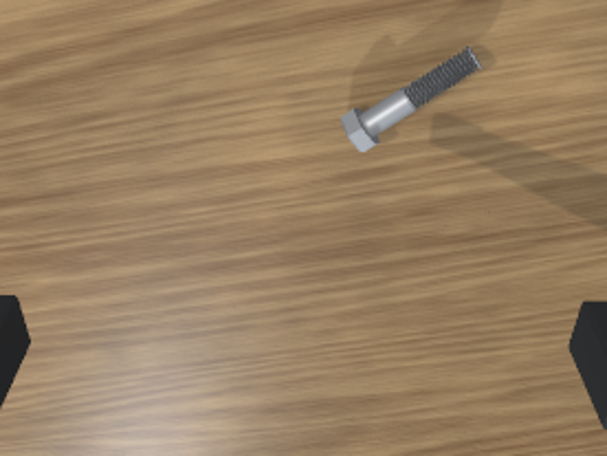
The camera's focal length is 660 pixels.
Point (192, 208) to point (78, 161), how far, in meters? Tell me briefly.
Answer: Looks like 0.049 metres.
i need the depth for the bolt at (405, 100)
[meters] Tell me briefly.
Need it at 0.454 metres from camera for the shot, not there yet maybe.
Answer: 0.232 metres, roughly.
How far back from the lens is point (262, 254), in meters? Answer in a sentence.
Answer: Point (262, 254) sits about 0.293 metres away.
